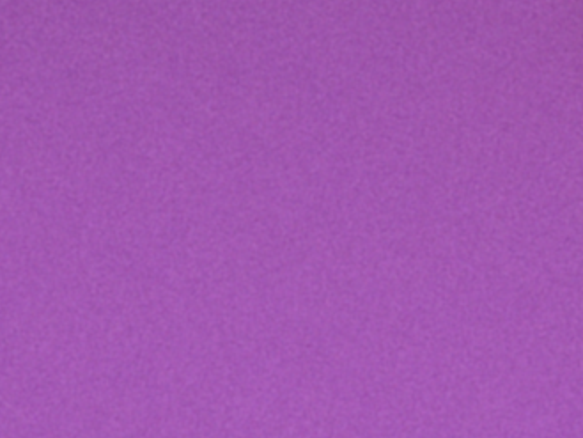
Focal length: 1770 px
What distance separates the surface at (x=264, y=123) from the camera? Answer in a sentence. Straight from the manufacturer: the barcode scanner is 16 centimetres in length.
The surface at (x=264, y=123) sits 42.6 centimetres from the camera.
